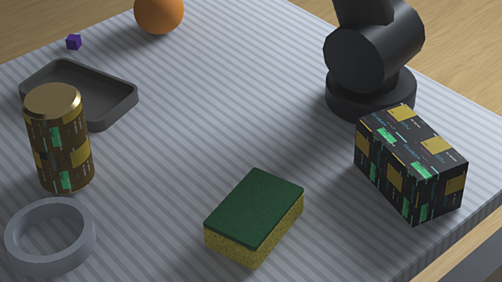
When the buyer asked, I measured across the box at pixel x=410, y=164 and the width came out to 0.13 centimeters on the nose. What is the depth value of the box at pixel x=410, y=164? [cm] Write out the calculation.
0.13 centimeters can't be right, so I'll go by the picture.
Physical size ≈ 9.4 cm
Opposite edges: (378, 190), (439, 135)
Size in the image = √((439 − 378)² + (190 − 135)²) = 82 px
Focal length ≈ 770 px
Distance = focal length × physical size / size in the image = 770 × 9.4 / 82 = 88.3 cm
